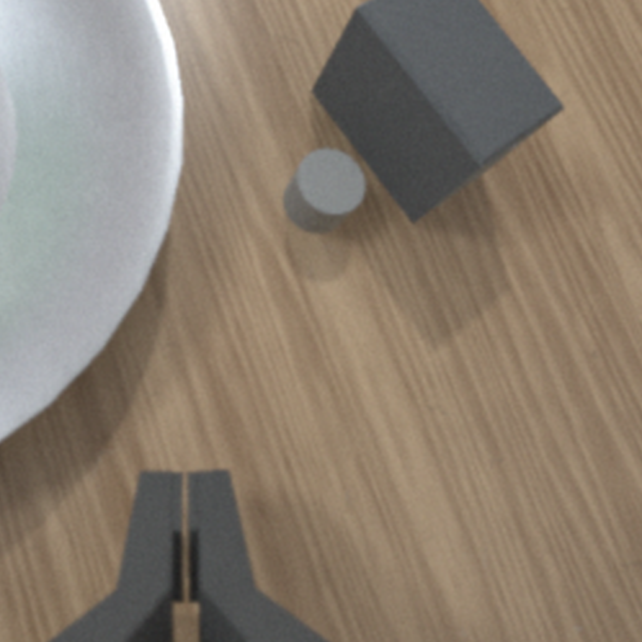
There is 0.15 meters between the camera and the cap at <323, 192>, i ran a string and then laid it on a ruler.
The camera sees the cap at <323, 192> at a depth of 0.15 meters.
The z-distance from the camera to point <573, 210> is 0.197 meters.
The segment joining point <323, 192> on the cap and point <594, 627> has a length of 0.135 meters.
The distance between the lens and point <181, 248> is 0.142 meters.
